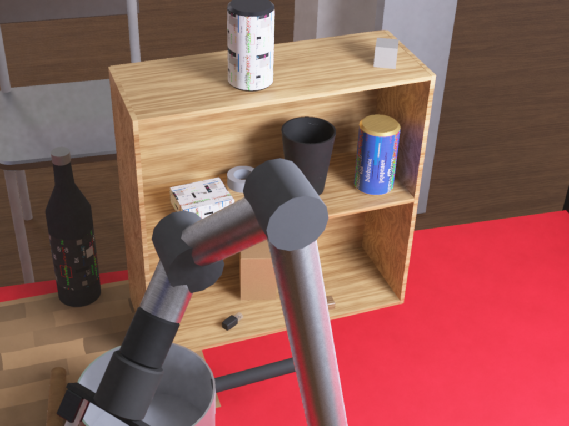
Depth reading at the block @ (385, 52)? approx. 1.35 metres
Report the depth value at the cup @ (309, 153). approx. 1.41 metres
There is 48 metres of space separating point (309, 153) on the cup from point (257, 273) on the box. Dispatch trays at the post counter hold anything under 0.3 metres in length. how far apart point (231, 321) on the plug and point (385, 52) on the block approx. 0.53 metres
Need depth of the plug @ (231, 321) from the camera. approx. 1.54 metres
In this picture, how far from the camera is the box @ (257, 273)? approx. 1.57 metres
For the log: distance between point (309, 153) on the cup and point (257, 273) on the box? That 48 metres doesn't fit this picture. I'd estimate 0.27 metres.
